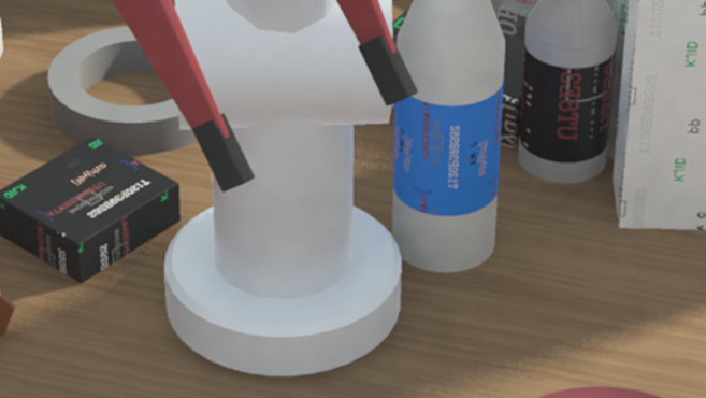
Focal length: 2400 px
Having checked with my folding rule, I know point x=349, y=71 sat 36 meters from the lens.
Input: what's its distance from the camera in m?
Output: 36 meters can't be right. It looks like about 1.21 meters.
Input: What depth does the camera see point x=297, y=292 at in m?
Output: 1.31 meters.
